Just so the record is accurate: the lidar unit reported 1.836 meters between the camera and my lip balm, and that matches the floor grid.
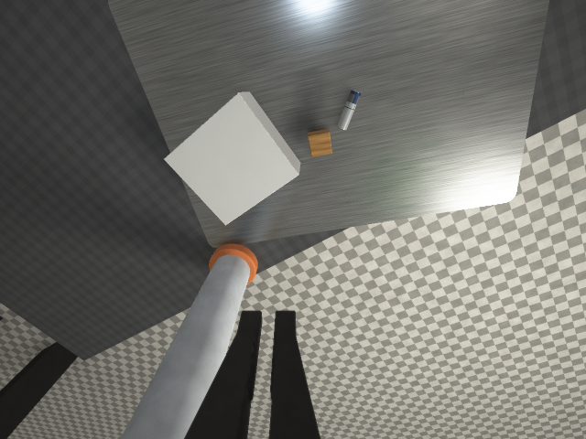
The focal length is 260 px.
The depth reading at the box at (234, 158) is 0.343 meters.
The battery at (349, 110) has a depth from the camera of 0.355 meters.
